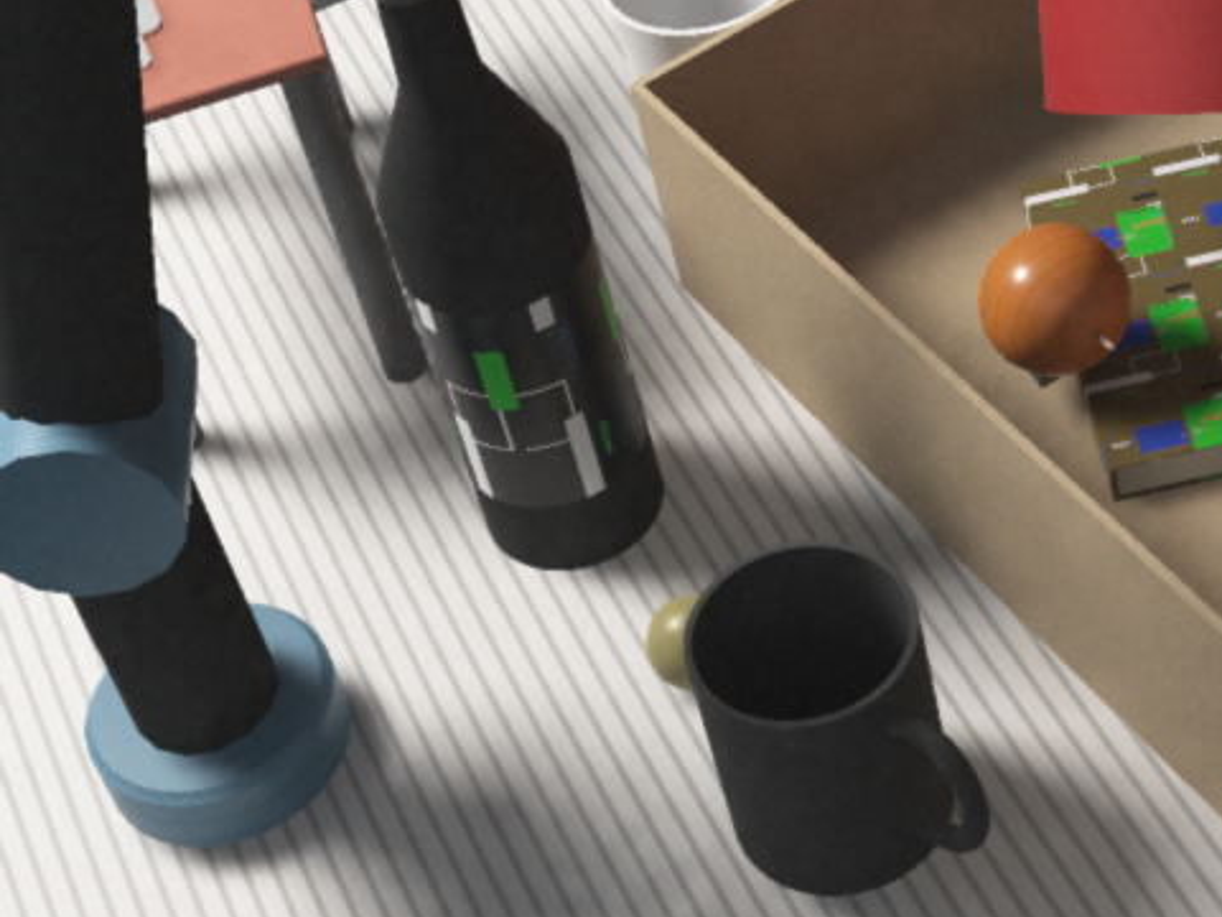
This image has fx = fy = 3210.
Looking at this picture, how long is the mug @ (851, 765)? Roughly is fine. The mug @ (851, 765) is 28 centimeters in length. 28 centimeters
